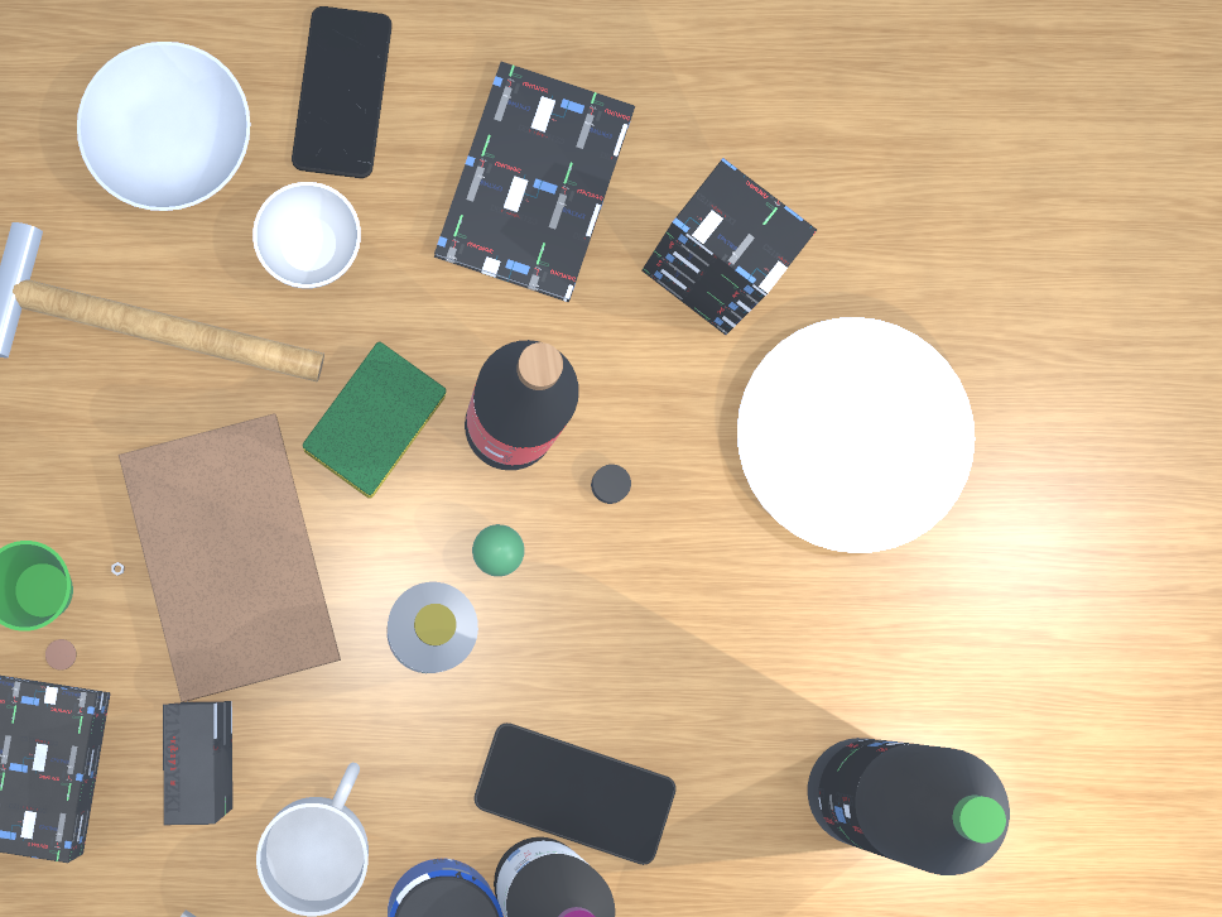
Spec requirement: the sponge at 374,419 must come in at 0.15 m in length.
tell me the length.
0.11 m
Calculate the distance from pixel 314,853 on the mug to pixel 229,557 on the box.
0.25 m
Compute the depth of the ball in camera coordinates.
1.5 m
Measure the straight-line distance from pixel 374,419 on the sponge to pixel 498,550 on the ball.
0.15 m
